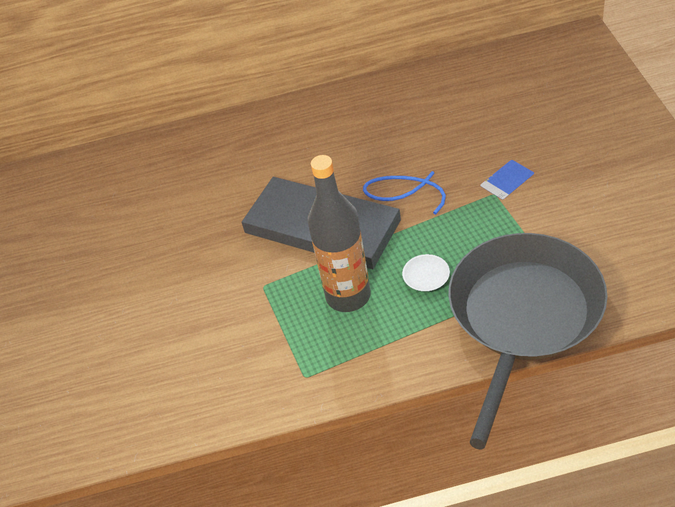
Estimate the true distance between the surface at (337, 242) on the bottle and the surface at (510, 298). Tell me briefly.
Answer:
Just about 1 ft.
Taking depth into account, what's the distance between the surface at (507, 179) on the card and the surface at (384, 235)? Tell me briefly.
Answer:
About 0.9 ft, straight-line.
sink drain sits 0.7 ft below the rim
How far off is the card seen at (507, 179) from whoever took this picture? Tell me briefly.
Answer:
5.4 ft from the camera.
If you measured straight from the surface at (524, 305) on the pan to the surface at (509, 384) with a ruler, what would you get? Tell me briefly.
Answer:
2.1 ft or so.
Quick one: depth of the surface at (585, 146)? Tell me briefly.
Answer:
Somewhere near 5.5 ft.
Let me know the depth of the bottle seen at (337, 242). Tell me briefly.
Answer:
The depth is 4.5 ft.
